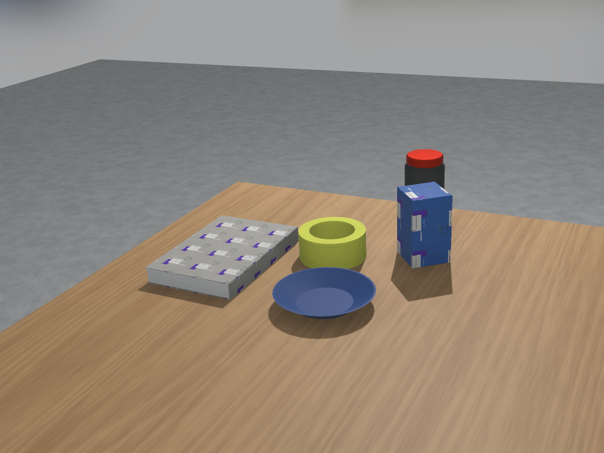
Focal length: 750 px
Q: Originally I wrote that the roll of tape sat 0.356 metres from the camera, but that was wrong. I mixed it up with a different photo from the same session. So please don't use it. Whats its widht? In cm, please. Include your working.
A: Depth ≈ 122.1 cm
Opposite edges: (299, 243), (365, 243)
Apparent size = 365 - 299 = 66 px
Real size = depth · apparent size / focal length = 122.1 · 66 / 750 = 10.7 cm
